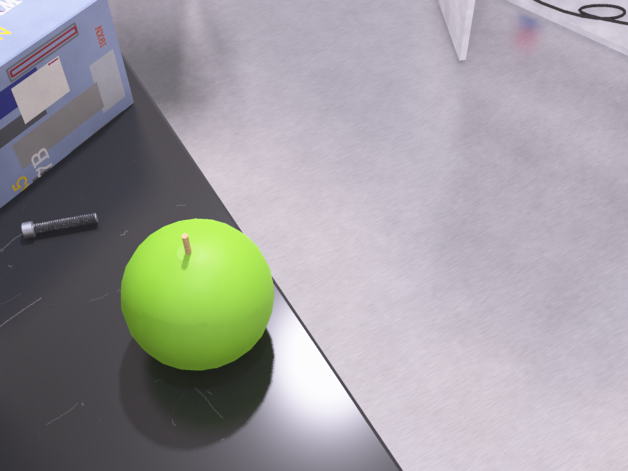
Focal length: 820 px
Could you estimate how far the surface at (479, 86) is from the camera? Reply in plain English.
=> 170.2 cm.
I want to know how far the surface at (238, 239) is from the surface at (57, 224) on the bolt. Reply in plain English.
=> That's roughly 11.5 cm.
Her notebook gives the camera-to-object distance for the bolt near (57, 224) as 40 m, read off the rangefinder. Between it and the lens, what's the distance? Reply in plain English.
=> That 40 m doesn't fit this picture. I'd estimate 39.6 cm.
